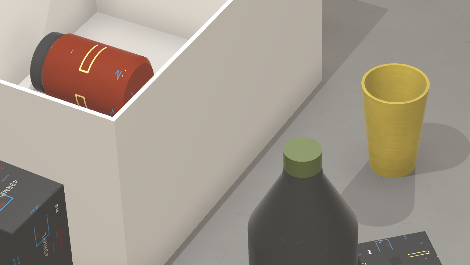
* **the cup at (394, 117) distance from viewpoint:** 169 cm
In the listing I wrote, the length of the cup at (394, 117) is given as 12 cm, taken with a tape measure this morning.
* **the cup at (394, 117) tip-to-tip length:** 12 cm
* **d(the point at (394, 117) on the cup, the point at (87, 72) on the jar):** 34 cm
